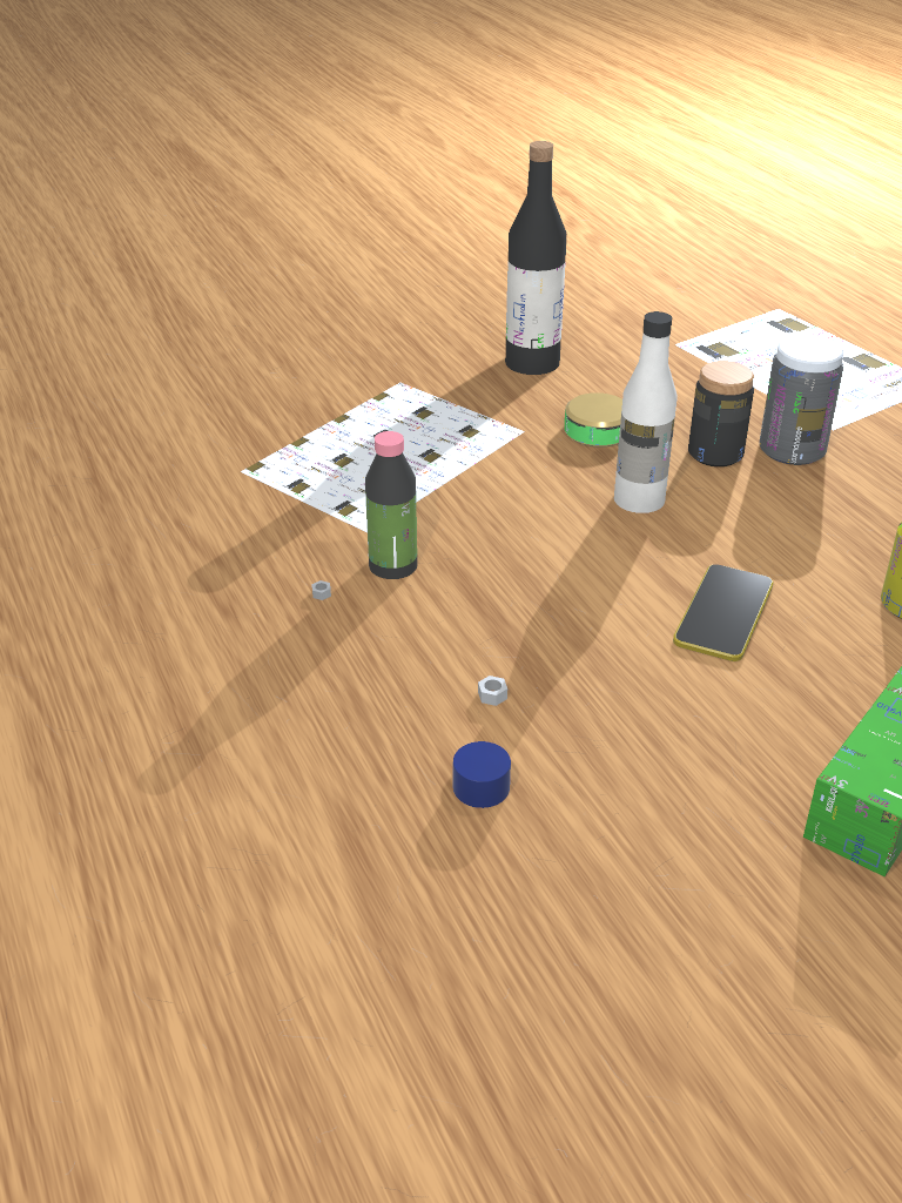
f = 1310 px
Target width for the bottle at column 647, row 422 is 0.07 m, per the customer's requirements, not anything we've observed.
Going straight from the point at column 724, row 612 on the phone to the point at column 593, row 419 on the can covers 0.37 m.
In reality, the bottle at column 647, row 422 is 0.06 m wide.
